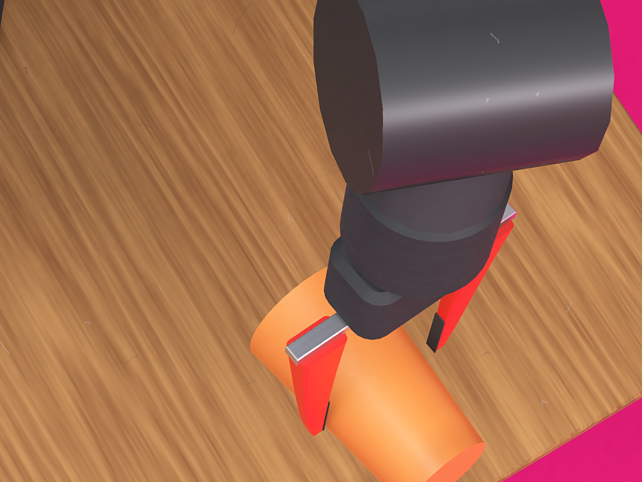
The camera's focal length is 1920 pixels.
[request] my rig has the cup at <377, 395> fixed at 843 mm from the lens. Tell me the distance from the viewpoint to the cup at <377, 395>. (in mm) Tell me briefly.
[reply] The camera is separated from the cup at <377, 395> by 843 mm.
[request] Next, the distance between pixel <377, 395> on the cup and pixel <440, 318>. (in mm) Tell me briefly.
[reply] The straight-line distance between pixel <377, 395> on the cup and pixel <440, 318> is 44 mm.
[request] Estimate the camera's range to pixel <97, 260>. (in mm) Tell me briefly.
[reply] Seen from the camera, pixel <97, 260> lies at a depth of 1000 mm.
